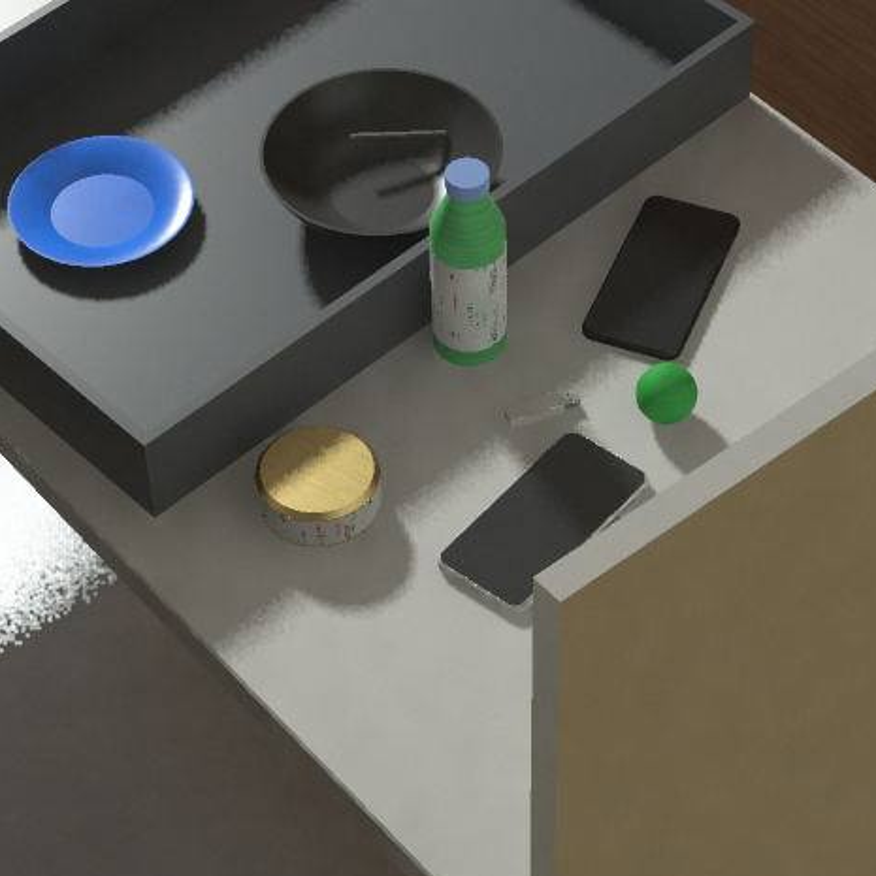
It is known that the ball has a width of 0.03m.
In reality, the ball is 0.03m wide.
